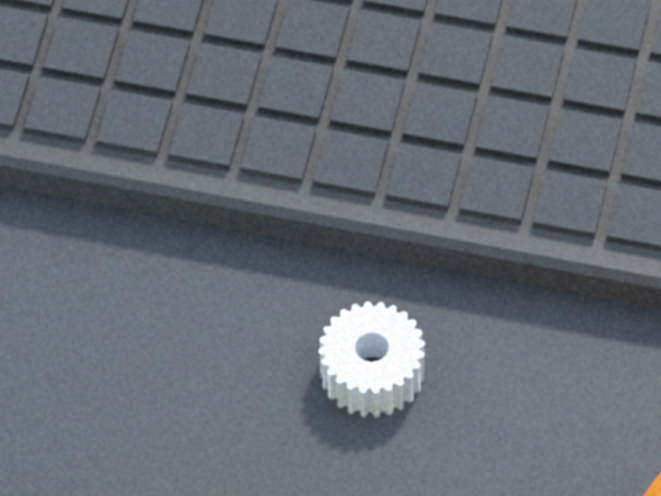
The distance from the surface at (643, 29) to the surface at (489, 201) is 0.07 meters.
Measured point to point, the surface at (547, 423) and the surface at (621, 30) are 0.11 meters apart.
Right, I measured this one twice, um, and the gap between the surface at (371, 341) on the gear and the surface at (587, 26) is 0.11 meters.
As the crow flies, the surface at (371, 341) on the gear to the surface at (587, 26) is 0.11 meters.
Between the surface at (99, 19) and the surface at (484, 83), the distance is 0.11 meters.
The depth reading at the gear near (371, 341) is 1.36 meters.
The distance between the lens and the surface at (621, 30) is 1.4 meters.
